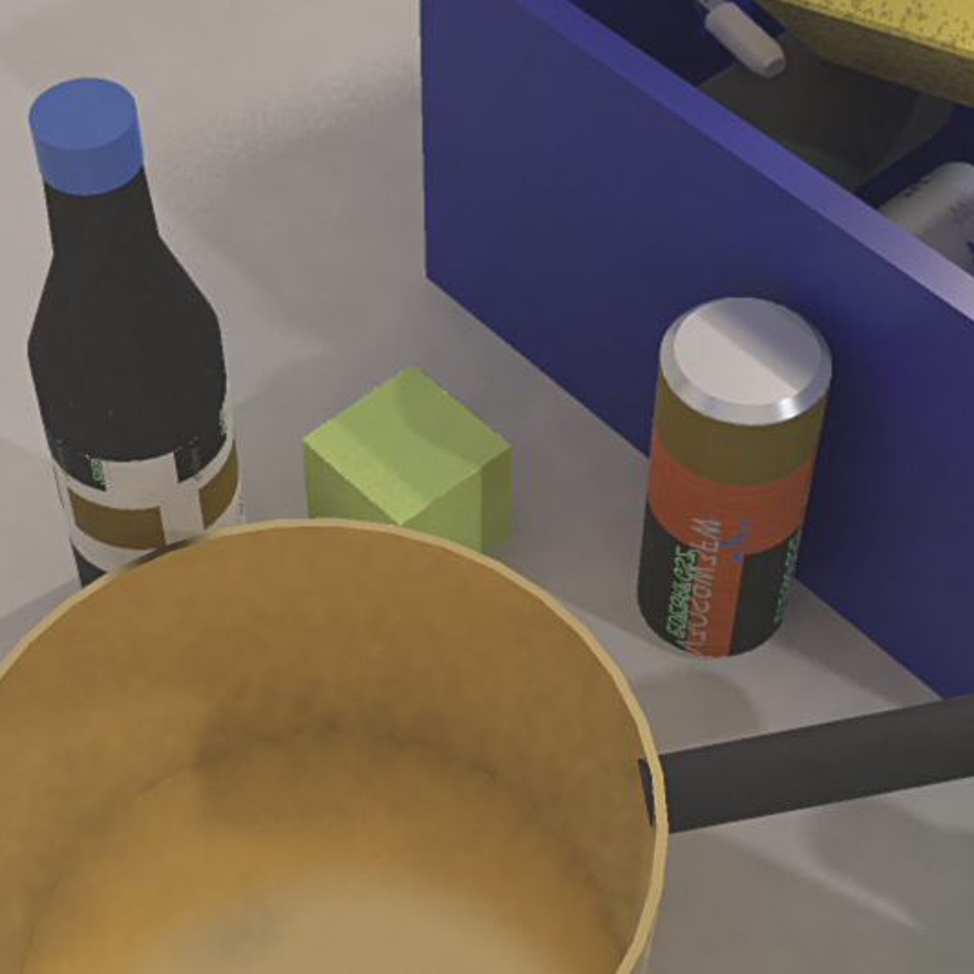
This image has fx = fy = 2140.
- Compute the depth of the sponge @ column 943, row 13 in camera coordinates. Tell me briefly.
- Its depth is about 27.2 inches.
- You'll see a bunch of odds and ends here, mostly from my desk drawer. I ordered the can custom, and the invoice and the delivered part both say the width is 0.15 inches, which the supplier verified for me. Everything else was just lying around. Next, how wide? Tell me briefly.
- 0.15 inches can't be right. It looks like about 2 inches.
